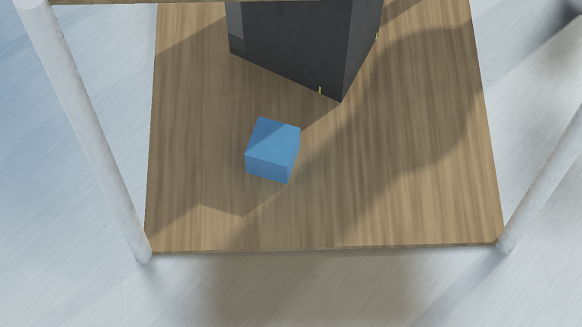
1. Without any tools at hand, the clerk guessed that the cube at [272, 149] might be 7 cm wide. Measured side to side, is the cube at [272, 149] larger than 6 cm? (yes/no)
No
